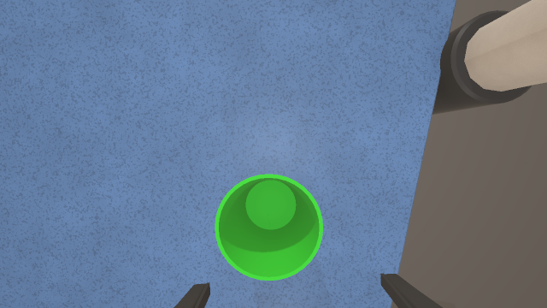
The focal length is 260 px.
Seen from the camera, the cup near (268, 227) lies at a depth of 282 mm.
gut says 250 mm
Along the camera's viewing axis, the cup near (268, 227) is 282 mm out.
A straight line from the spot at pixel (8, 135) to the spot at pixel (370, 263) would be 417 mm long.
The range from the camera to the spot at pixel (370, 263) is 287 mm.
